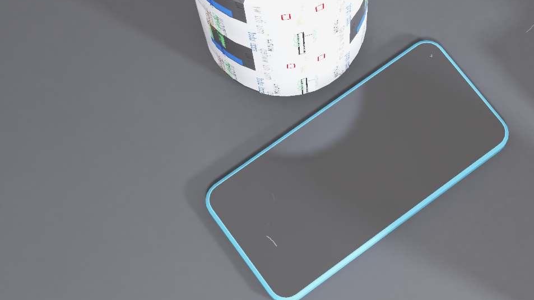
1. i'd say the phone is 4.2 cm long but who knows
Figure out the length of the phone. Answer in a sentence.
My estimate is 15.1 cm.
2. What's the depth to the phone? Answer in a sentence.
It's 57.2 cm away.
